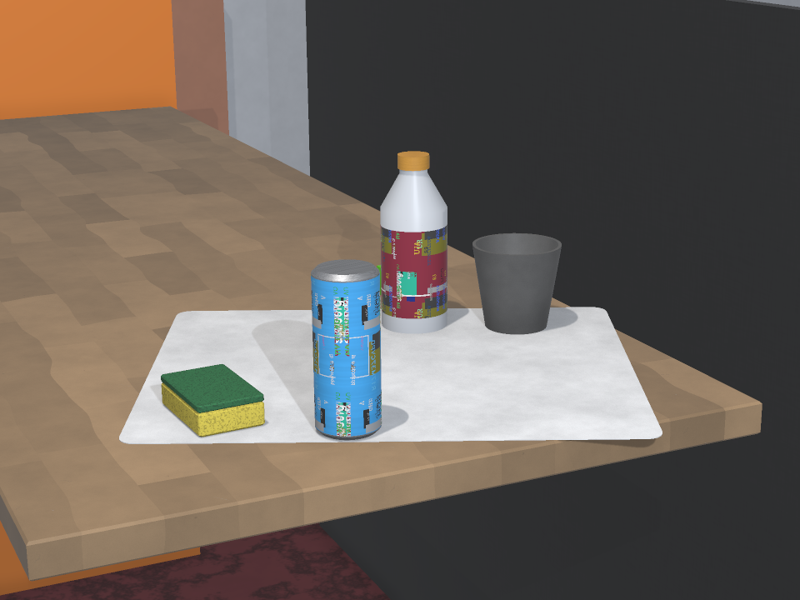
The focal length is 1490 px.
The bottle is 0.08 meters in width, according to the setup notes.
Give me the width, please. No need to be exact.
0.08 meters
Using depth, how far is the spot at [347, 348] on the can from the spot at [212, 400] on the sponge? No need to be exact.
0.16 meters
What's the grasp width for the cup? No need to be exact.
0.09 meters
